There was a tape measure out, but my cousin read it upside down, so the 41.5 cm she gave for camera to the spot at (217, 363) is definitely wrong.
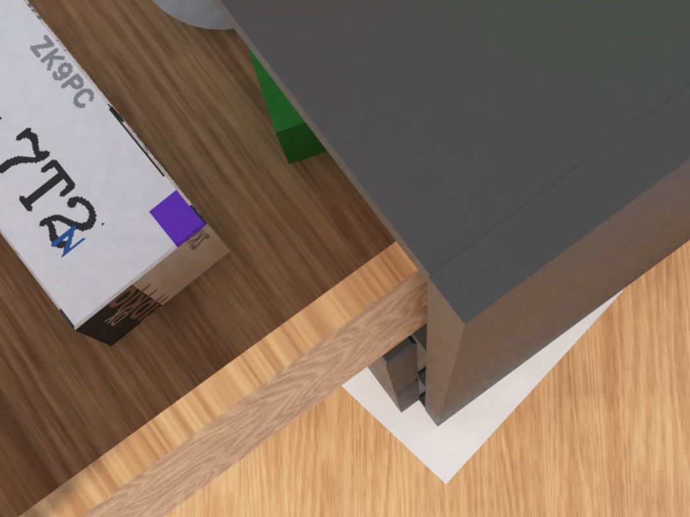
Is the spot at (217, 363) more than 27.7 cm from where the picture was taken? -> yes
